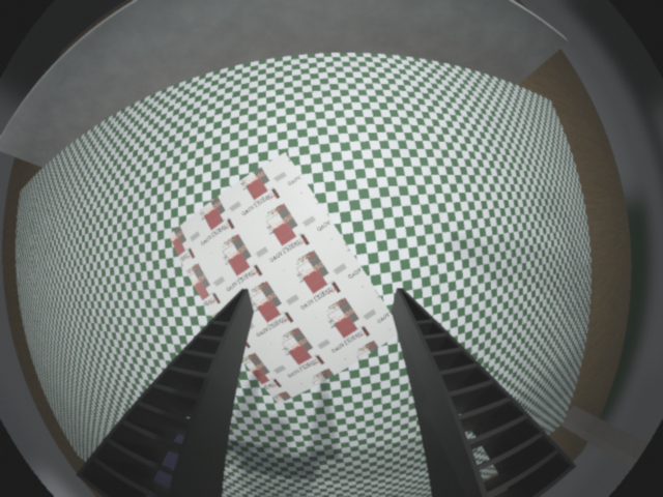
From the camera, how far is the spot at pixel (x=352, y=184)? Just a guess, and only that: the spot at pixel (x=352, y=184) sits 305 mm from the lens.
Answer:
The spot at pixel (x=352, y=184) sits about 303 mm away.
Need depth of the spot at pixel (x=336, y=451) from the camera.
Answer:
283 mm from the camera.
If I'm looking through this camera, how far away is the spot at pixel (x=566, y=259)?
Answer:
329 mm, roughly.
